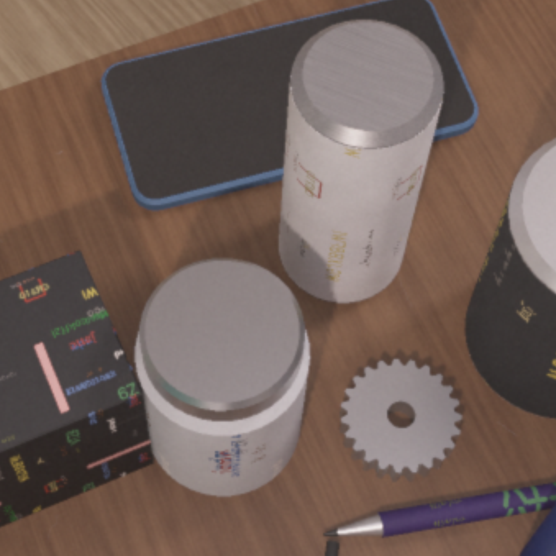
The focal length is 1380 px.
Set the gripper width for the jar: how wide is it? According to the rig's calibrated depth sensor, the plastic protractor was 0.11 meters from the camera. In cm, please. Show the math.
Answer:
Depth ≈ 48.2 cm
Endpoints: (138, 376), (305, 376)
Size in the image = 305 - 138 = 167 px
True size = depth × size in the image / focal length = 48.2 × 167 / 1380 = 5.8 cm
